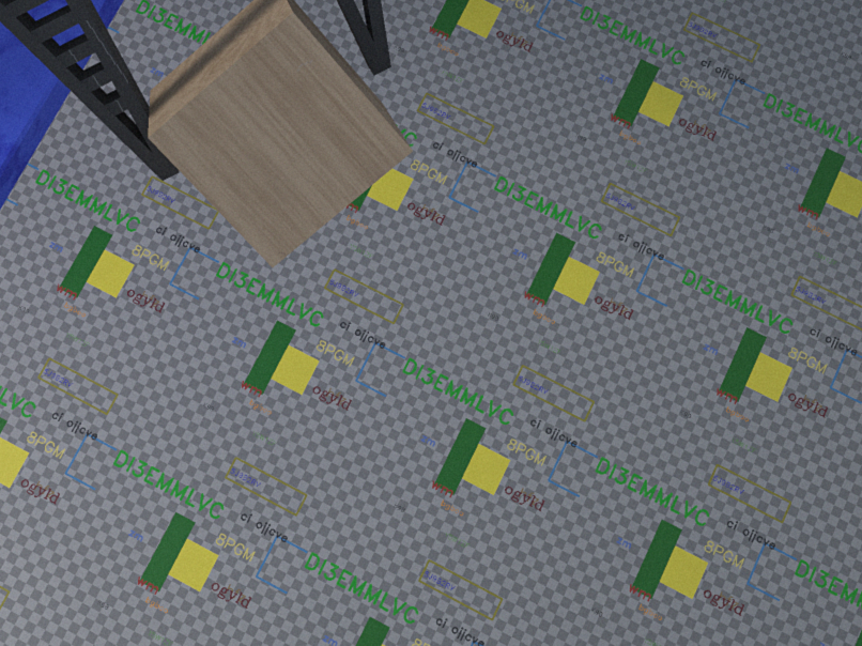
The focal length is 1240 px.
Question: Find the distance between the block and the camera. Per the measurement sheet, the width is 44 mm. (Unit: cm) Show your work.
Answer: Physical size ≈ 4.4 cm (given)
Edges: (199, 190), (347, 63)
Size in pixels = √((347 - 199)² + (190 - 63)²) = 195 px
Distance = focal length · physical size / size in pixels = 1240 · 4.4 / 195 = 28.0 cm
